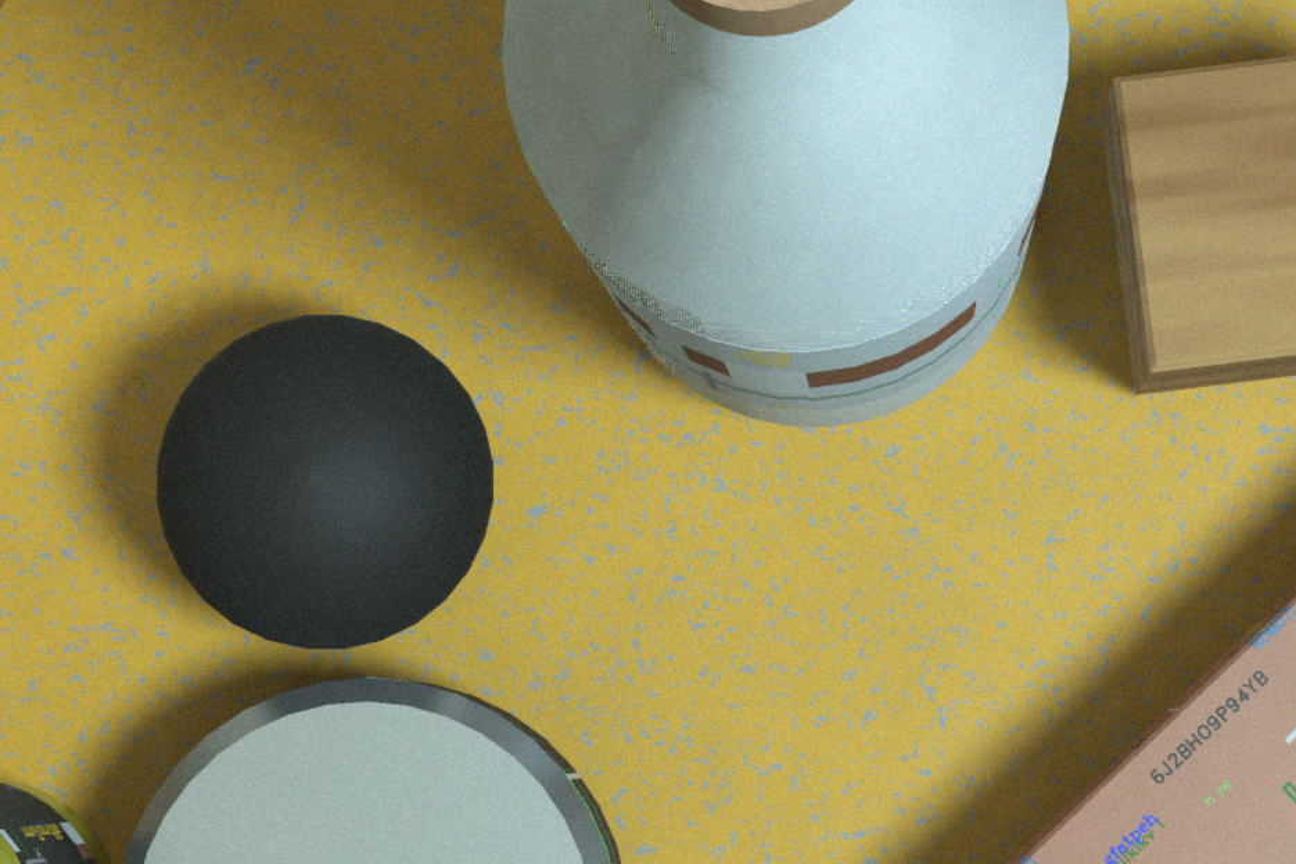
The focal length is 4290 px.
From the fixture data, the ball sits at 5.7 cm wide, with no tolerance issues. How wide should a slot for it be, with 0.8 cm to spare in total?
6.5 cm

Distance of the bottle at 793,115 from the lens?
About 53.9 cm

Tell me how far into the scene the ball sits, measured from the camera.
About 71.8 cm

